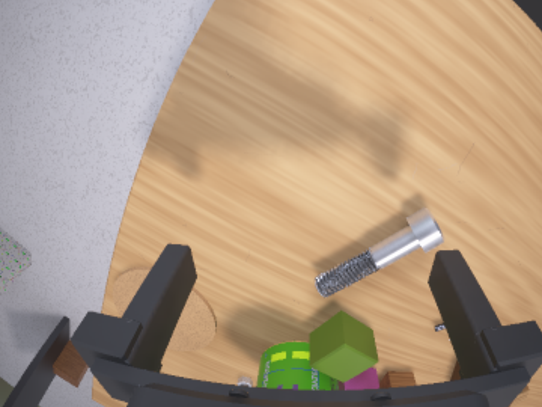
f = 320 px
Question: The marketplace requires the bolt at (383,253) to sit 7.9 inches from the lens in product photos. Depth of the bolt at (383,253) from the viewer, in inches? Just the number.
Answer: 6.9

